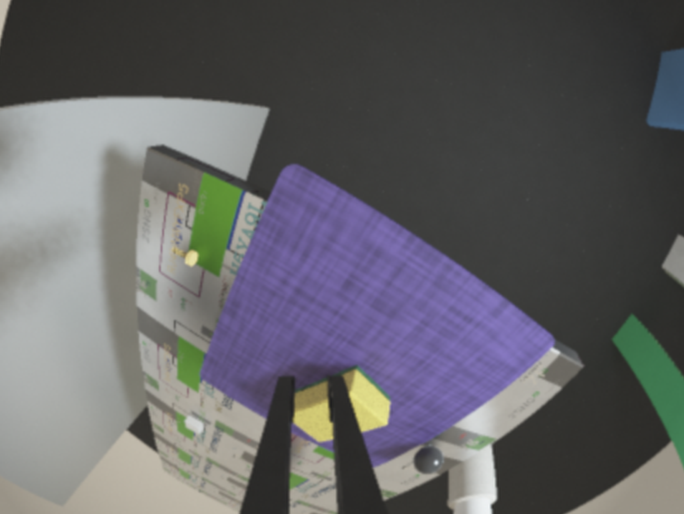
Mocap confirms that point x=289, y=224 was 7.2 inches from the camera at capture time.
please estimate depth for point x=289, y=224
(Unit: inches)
Using the given value, 7.2 inches.
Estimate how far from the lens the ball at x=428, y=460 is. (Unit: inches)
It's 9 inches away.
